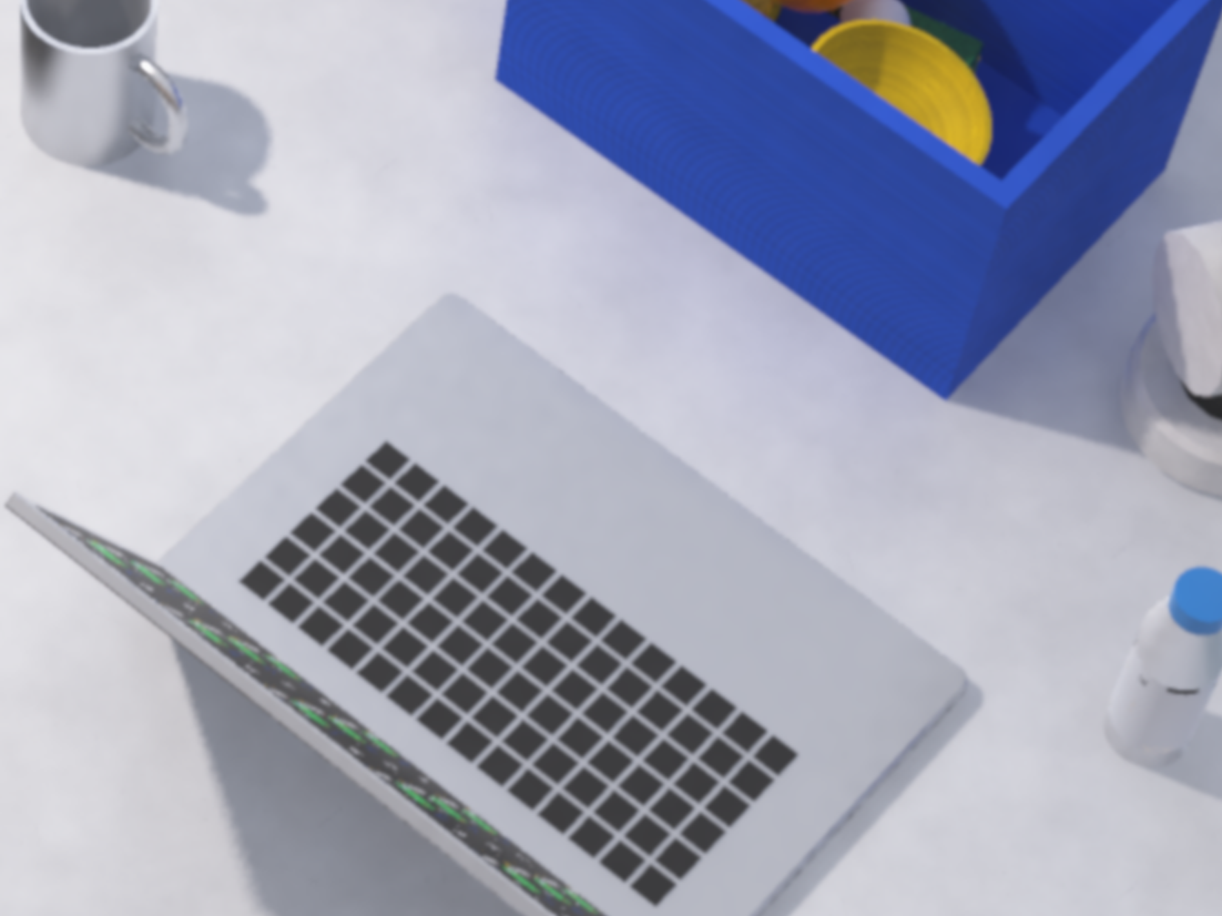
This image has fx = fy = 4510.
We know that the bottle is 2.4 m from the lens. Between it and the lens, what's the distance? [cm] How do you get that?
Depth = 240.0 cm (your figure)
There's nothing to calculate: the depth is 240.0 cm.
